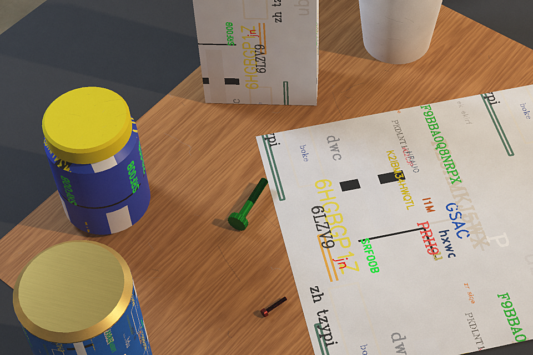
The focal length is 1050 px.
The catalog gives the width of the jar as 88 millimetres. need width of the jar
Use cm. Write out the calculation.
True span: about 8.8 cm (given)
Answer: 8.8 cm
